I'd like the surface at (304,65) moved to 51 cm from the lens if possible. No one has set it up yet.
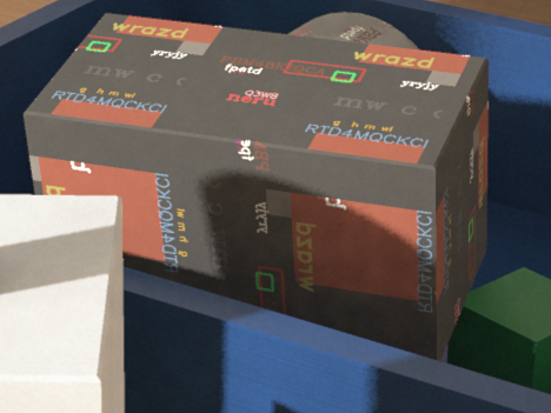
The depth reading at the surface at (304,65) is 59.2 cm.
